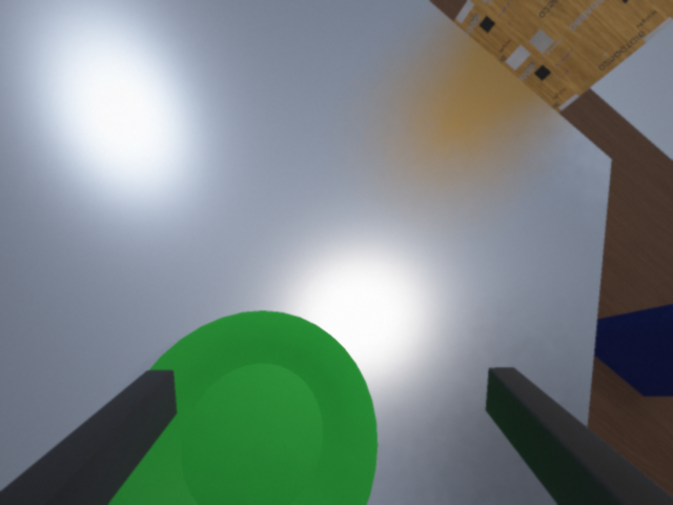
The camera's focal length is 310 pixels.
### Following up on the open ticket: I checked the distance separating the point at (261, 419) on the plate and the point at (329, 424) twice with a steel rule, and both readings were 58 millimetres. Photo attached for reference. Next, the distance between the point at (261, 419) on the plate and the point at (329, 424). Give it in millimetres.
58 millimetres

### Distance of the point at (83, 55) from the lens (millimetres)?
about 326 millimetres

